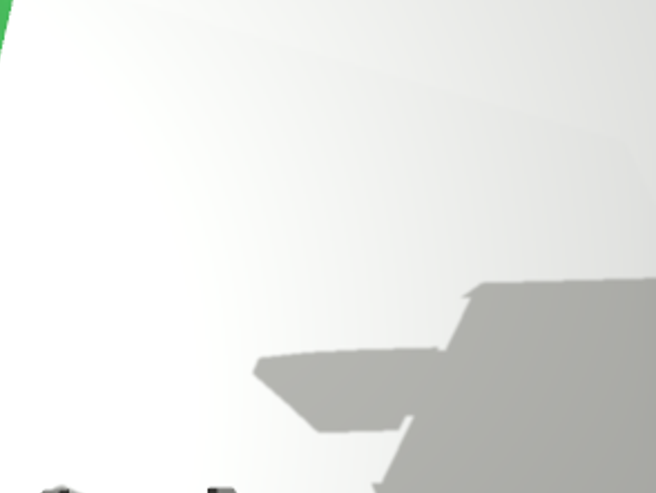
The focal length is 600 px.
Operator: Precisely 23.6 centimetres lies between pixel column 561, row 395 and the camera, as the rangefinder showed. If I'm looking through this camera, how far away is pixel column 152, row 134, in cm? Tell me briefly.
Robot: 19 centimetres.
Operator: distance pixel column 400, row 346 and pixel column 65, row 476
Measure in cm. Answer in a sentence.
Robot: It comes to 12.4 centimetres.
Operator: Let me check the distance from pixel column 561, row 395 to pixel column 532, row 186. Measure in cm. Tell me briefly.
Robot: 7.4 centimetres
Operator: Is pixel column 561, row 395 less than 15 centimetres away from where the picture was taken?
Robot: no
